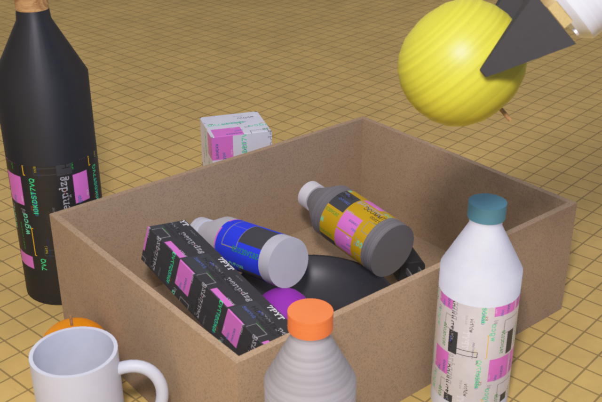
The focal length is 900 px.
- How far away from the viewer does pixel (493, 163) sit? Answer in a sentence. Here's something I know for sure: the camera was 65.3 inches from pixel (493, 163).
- That's 65.3 inches.
